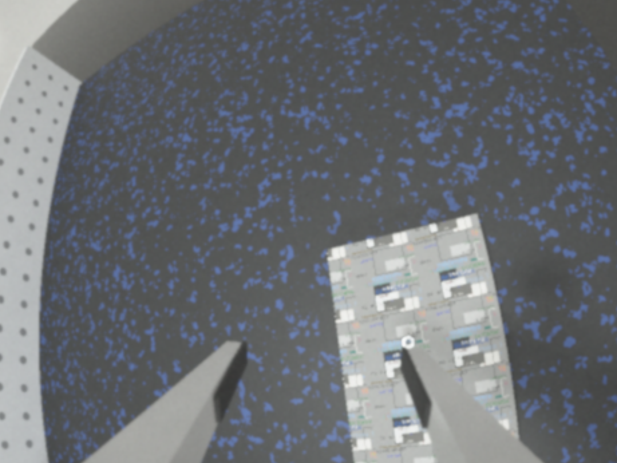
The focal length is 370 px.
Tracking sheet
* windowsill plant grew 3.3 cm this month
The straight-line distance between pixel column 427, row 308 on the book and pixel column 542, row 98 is 26.1 cm.
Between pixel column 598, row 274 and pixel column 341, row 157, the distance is 29.7 cm.
